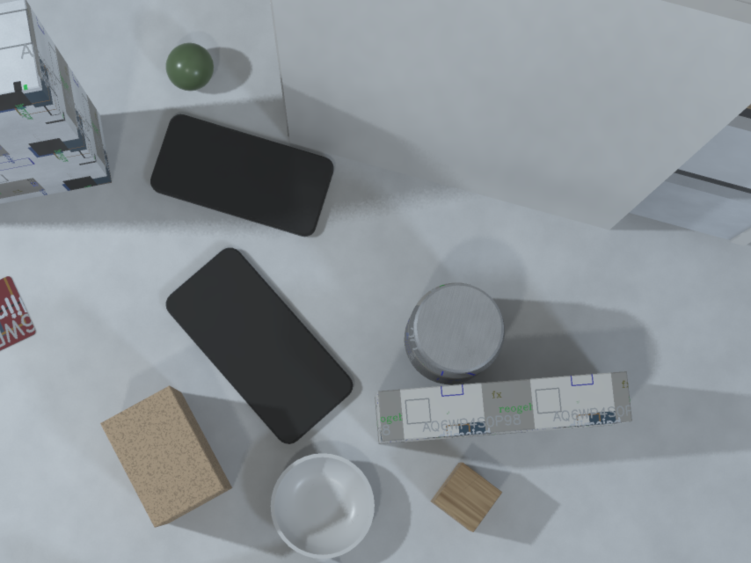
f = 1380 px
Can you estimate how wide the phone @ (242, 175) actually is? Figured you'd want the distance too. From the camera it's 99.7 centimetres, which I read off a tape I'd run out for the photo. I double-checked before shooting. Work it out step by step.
Depth = 99.7 cm (your figure)
Edge pixels: (230, 214), (254, 135)
Size in pixels = √((254 - 230)² + (214 - 135)²) = 83 px
True size = depth · size in pixels / focal length = 99.7 · 83 / 1380 = 6.0 cm
